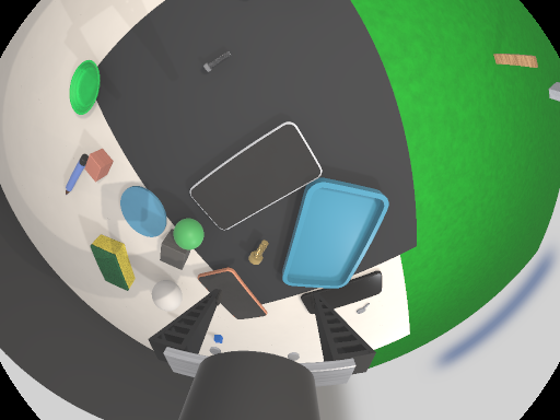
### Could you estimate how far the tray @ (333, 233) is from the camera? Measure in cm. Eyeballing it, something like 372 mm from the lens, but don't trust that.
Approximately 27.2 centimeters.

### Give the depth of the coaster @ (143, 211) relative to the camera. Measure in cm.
Depth: 24.9 centimeters.

